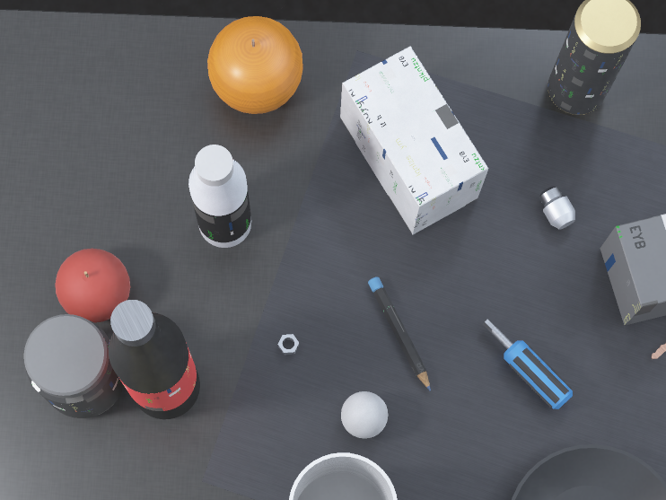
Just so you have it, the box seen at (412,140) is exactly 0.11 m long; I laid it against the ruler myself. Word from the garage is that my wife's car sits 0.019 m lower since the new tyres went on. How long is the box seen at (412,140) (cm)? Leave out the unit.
11
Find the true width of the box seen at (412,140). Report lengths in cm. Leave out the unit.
6.7
